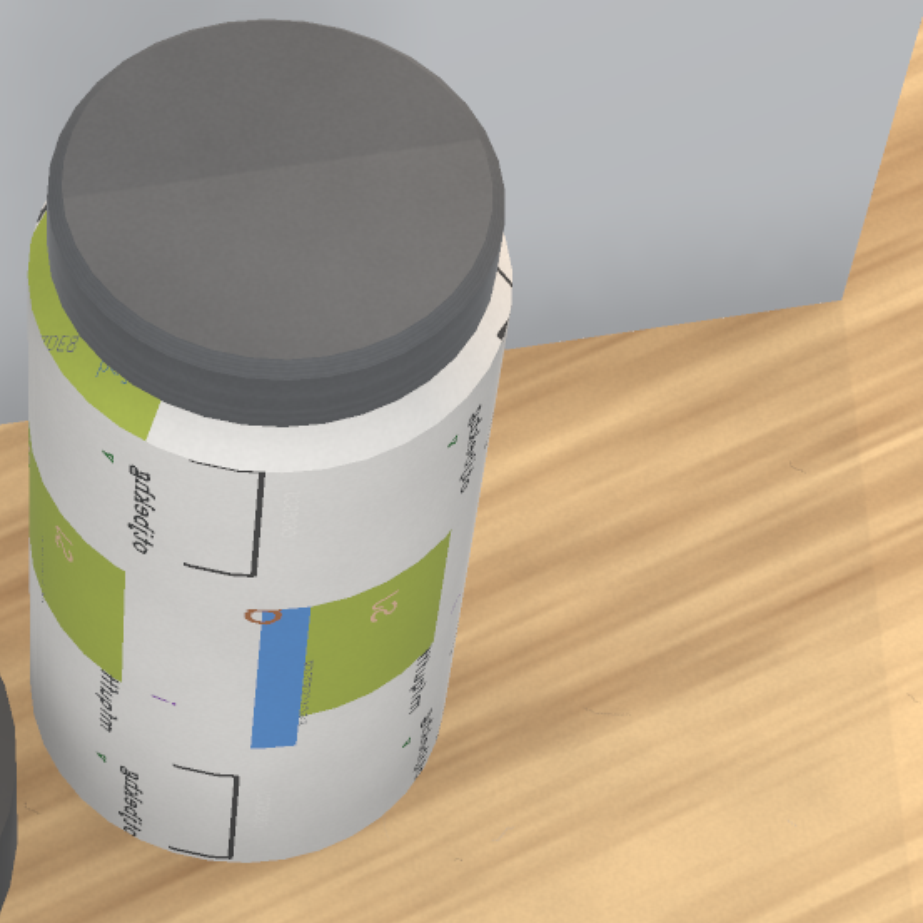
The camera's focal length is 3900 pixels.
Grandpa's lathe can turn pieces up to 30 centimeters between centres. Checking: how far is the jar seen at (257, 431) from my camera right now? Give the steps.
Physical span ~ 6.8 cm
Edge pixels: (29, 440), (488, 440)
Apparent span = 488 - 29 = 459 px
Distance from the camera = focal length * physical span / apparent span = 3900 * 6.8 / 459 = 57.8 cm
